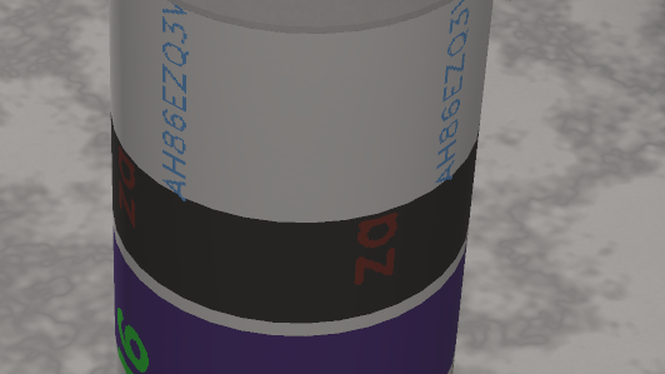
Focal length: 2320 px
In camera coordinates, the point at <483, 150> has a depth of 19.4 inches.
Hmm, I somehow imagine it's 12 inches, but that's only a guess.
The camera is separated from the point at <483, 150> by 19.4 inches.
